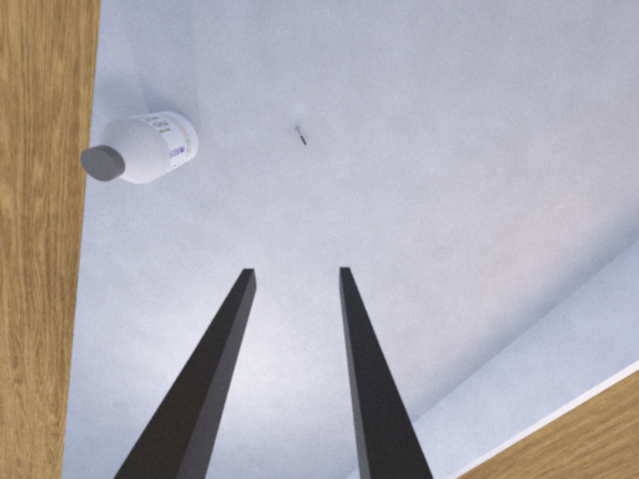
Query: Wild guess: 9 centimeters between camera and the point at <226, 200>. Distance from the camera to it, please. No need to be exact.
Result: Around 43 centimeters.
